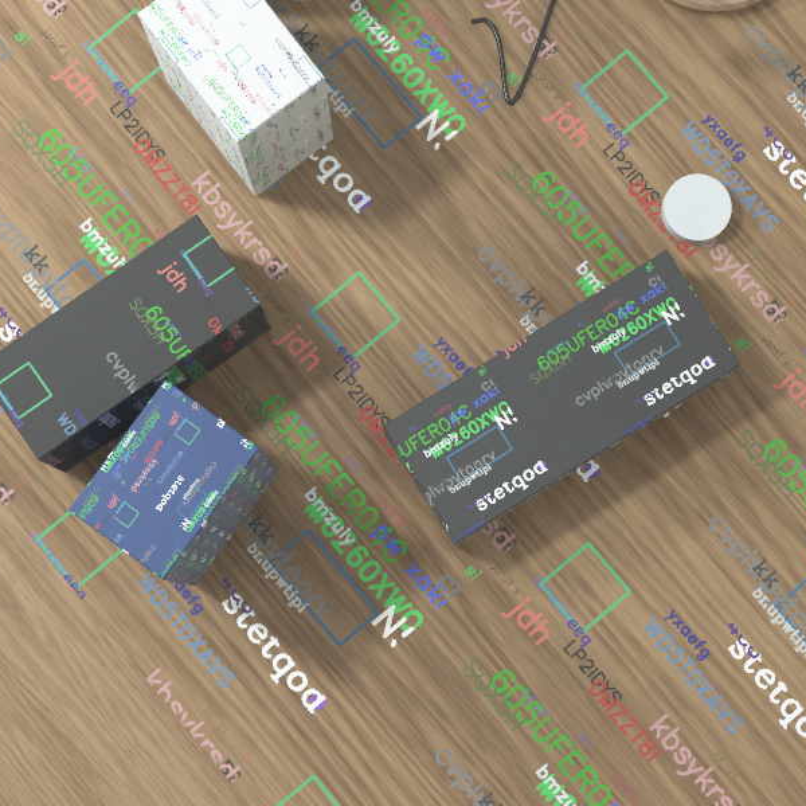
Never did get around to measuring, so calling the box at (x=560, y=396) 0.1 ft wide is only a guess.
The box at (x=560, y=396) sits 4.1 ft from the camera.
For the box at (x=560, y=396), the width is 0.3 ft.
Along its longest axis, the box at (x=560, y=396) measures 0.7 ft.
